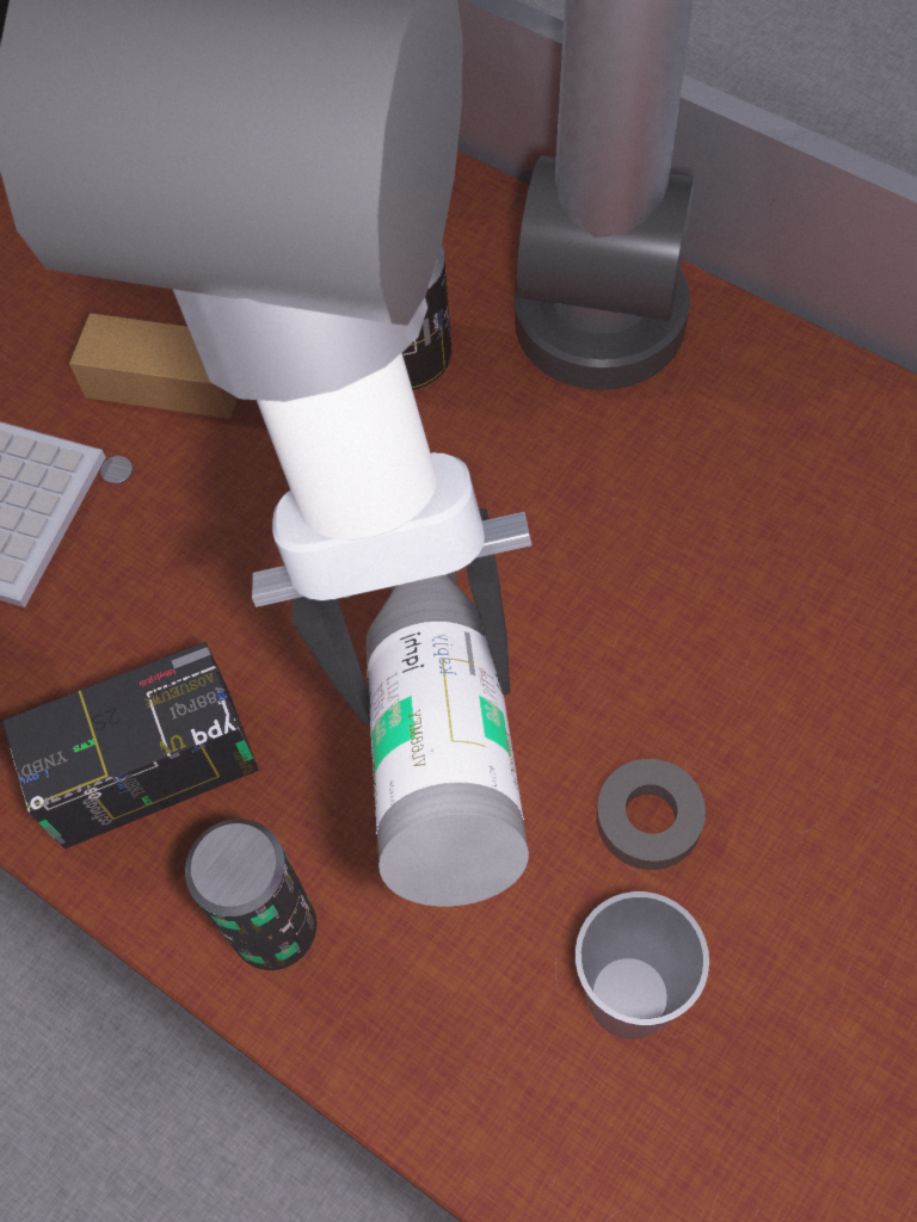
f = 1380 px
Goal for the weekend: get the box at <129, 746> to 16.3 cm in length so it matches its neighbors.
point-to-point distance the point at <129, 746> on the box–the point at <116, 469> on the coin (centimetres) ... 26.1
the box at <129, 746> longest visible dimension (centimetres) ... 13.3
